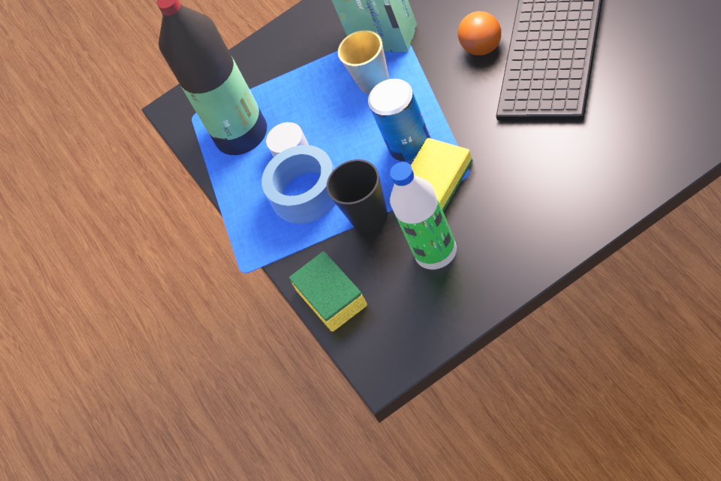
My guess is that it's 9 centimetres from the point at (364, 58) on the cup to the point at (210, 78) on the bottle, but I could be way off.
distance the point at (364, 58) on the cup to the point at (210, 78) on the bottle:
27 centimetres
